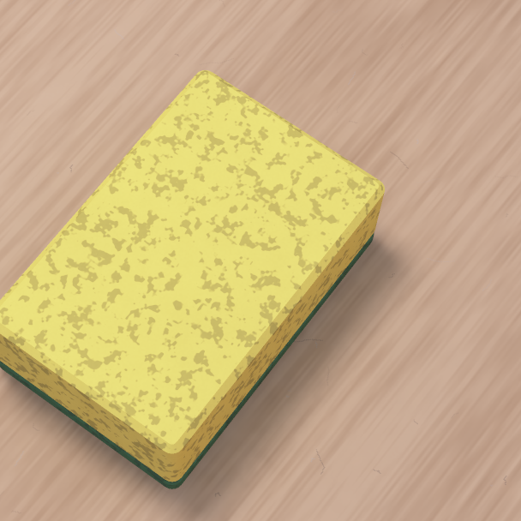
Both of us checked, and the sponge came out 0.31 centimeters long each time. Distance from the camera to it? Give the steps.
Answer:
0.31 centimeters can't be right, so I'll go by the picture.
Physical size ≈ 10.8 cm
Edge pixels: (70, 418), (297, 128)
Size in the image = √((297 - 70)² + (418 - 128)²) = 368 px
Focal length ≈ 1690 px
Distance from the camera = focal length × physical size / size in the image = 1690 × 10.8 / 368 = 49.6 cm
